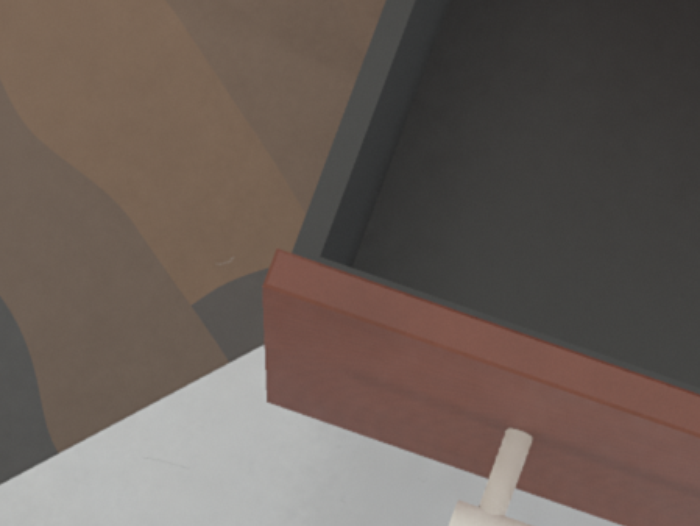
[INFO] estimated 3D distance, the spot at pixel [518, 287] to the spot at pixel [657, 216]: 0.05 m
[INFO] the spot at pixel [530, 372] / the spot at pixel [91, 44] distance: 0.51 m
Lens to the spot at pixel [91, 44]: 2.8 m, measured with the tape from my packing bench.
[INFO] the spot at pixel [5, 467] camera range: 2.76 m
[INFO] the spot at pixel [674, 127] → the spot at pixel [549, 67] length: 0.04 m
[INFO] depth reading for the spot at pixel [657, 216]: 2.46 m
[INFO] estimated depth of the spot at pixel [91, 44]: 2.8 m
